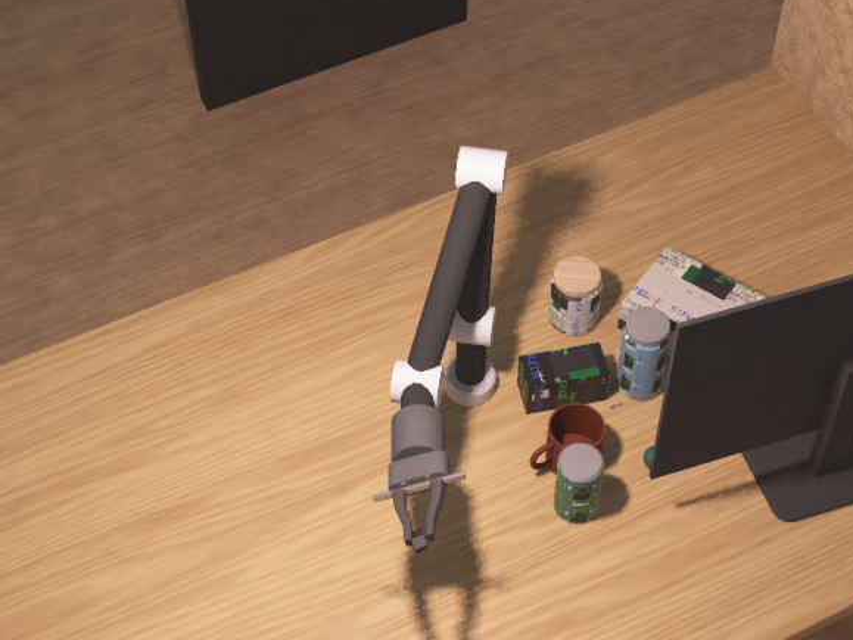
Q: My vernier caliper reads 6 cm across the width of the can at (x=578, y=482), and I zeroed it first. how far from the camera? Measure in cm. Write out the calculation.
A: Physical span = 6.0 cm (as stated)
Edge pixels: (555, 480), (599, 485)
Span in pixels = √((599 − 555)² + (485 − 480)²) = 44 px
Focal length ≈ 1670 px
Depth = focal length × physical span ÷ span in pixels = 1670 × 6.0 ÷ 44 = 227.7 cm
